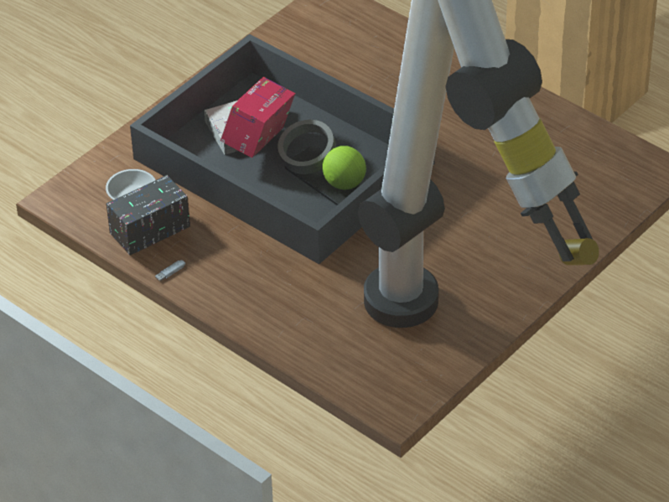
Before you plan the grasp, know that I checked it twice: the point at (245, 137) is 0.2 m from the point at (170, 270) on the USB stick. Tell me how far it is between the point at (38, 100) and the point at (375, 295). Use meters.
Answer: Straight line: 1.4 m.
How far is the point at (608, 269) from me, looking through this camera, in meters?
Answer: 3.6 m from the camera.
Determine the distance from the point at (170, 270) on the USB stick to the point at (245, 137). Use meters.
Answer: Straight line: 0.2 m.
